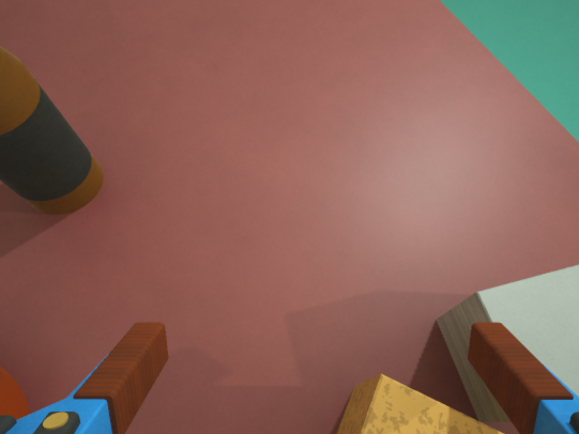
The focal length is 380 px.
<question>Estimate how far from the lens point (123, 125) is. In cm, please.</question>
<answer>24.6 cm.</answer>
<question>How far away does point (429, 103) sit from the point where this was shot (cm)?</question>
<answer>25.6 cm.</answer>
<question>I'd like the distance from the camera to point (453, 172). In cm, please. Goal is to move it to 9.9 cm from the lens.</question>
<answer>22.9 cm.</answer>
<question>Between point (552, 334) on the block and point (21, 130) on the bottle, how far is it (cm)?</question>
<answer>22.9 cm.</answer>
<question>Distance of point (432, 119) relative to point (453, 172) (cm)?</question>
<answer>4.3 cm.</answer>
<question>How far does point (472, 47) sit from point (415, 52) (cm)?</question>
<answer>4.4 cm.</answer>
